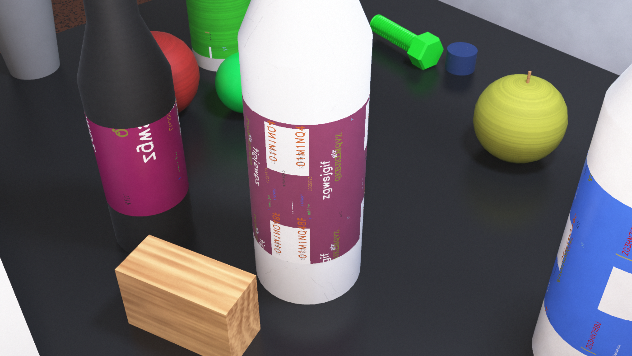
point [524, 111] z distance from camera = 562 mm
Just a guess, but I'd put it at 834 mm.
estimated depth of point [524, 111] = 562 mm
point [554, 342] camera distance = 424 mm
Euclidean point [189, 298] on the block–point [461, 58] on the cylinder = 408 mm
